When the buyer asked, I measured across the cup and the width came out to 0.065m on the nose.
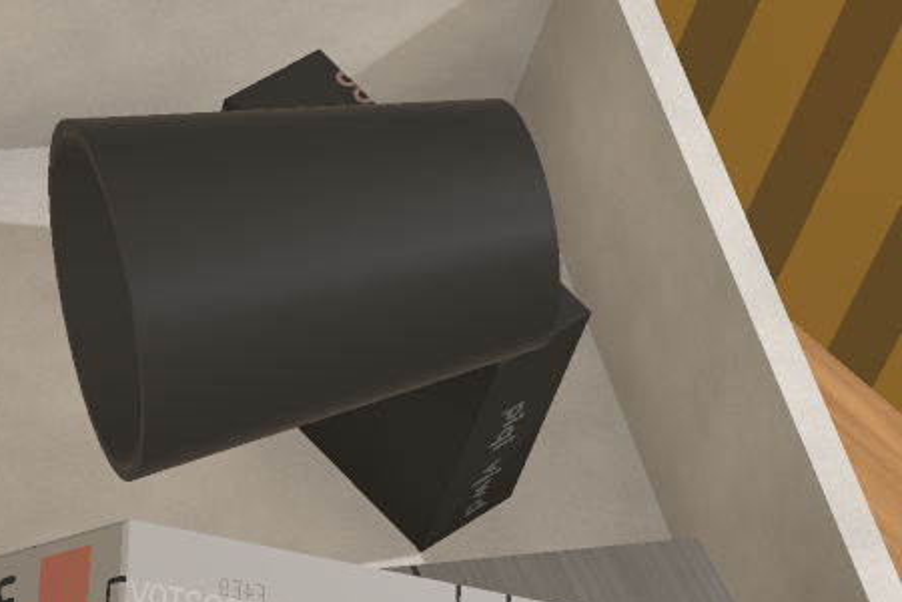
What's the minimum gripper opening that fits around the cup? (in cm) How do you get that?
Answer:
Physical size = 6.5 cm (your figure)
No estimate is needed, so the answer is 6.5 cm.
